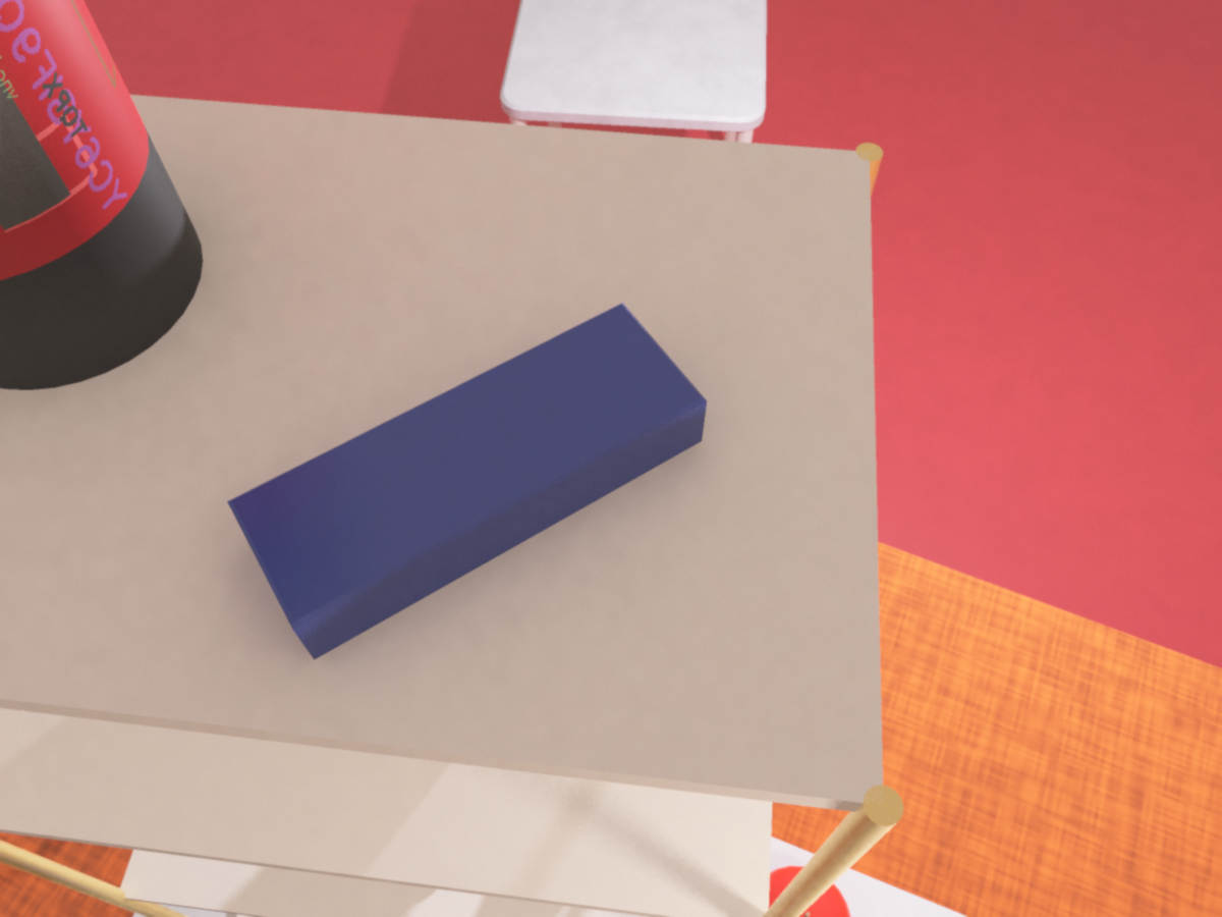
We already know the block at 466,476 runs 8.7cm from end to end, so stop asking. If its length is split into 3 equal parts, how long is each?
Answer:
2.9cm
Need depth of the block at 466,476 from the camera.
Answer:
Roughly 18.9cm
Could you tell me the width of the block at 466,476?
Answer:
Roughly 3.3cm
